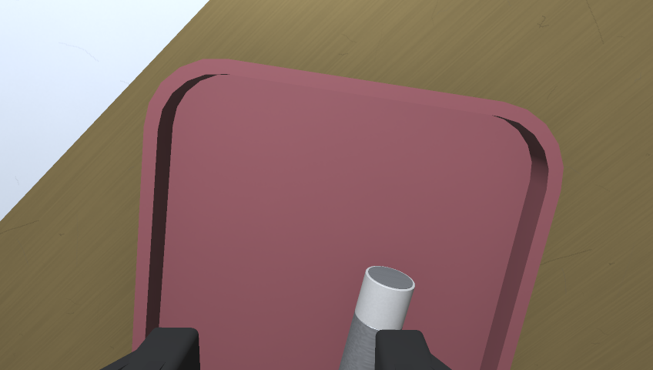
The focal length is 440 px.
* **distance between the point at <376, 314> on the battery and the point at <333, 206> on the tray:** 0.041 m
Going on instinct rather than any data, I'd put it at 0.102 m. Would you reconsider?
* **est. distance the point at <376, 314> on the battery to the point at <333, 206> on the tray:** 0.041 m
